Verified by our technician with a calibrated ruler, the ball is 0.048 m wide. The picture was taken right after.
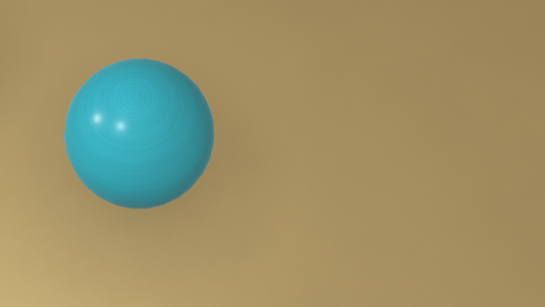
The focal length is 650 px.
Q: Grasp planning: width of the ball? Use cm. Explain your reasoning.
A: Actual span ≈ 4.8 cm (from the question)
There's nothing to calculate: the width is 4.8 cm.
